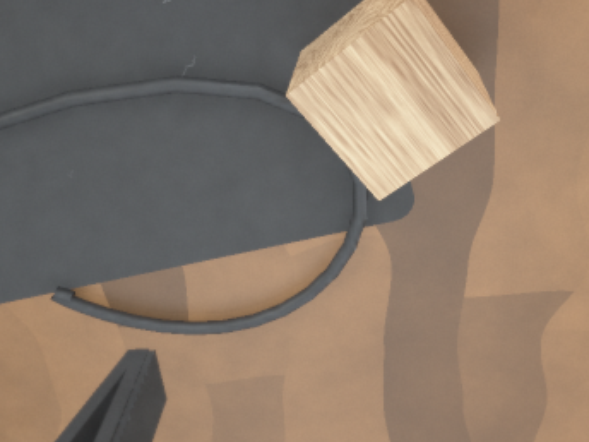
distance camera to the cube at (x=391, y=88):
192 mm.
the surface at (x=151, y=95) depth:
250 mm.
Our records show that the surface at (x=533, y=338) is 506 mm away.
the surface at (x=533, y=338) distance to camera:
506 mm.
